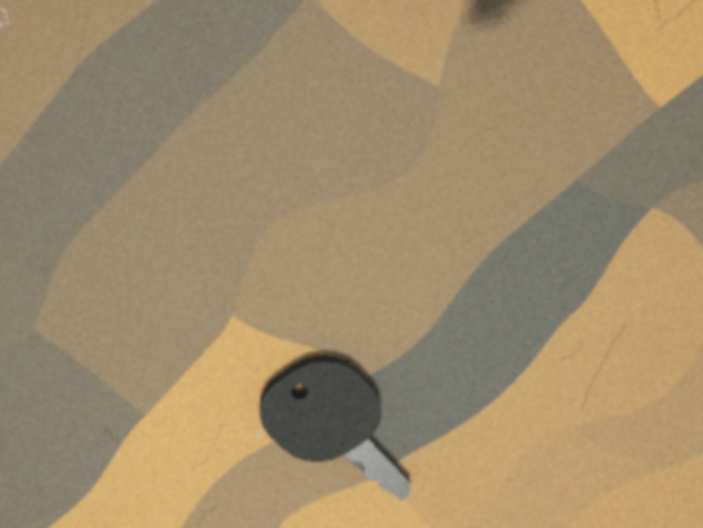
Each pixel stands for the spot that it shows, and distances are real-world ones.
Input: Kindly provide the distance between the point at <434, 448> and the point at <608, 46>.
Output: ~10 centimetres
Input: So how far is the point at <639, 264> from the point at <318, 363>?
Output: ~7.4 centimetres
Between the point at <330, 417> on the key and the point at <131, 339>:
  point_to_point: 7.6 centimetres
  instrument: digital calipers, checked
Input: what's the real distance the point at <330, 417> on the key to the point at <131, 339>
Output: 7.6 centimetres
